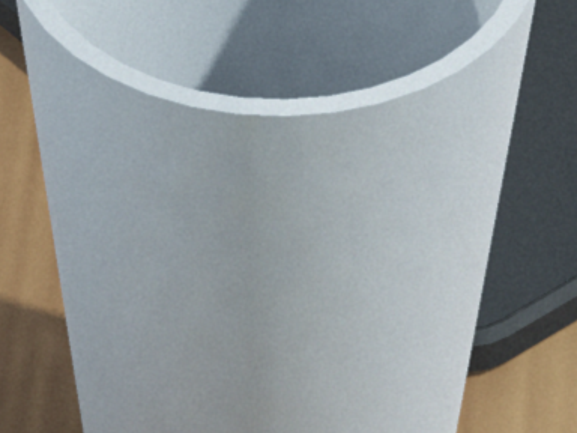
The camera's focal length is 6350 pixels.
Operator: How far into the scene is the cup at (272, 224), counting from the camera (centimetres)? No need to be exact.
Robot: 81 cm
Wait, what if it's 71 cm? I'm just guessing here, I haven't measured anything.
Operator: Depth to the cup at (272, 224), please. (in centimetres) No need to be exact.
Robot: 81 cm
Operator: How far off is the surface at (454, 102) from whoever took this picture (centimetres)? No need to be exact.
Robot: 80 cm
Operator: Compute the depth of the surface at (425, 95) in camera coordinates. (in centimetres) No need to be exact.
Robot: 80 cm
